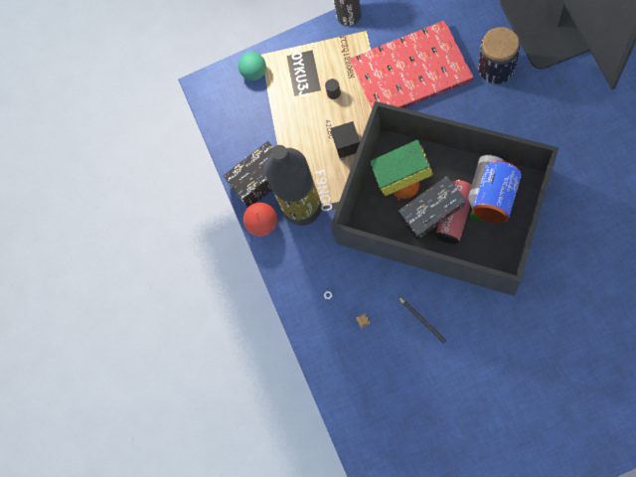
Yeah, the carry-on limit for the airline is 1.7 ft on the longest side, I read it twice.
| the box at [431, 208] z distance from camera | 5.7 ft. |
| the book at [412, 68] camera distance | 6.4 ft. |
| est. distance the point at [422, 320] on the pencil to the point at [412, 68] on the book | 1.9 ft. |
